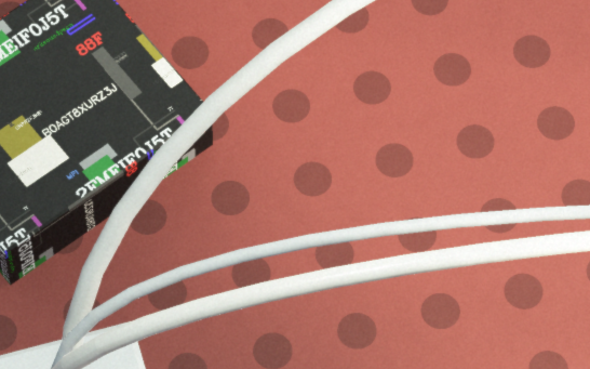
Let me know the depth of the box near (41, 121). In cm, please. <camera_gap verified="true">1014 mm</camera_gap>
The camera is separated from the box near (41, 121) by 101.4 cm.
